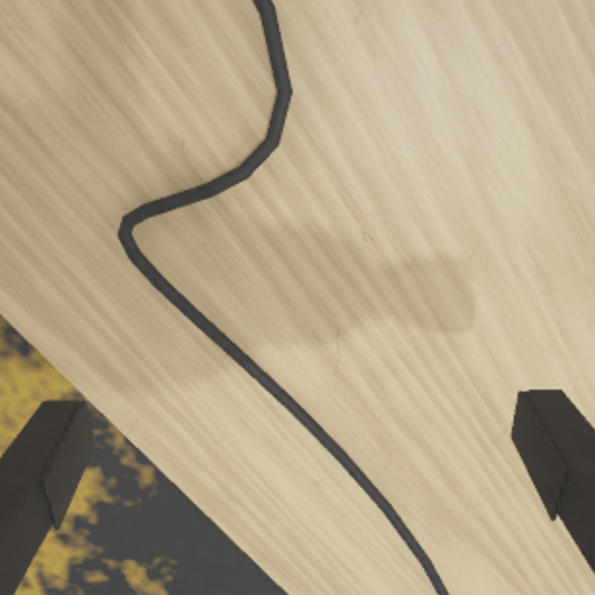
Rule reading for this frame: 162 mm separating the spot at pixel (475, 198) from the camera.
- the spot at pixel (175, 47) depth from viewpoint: 149 mm
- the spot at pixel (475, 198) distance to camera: 162 mm
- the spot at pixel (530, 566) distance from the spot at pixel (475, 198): 128 mm
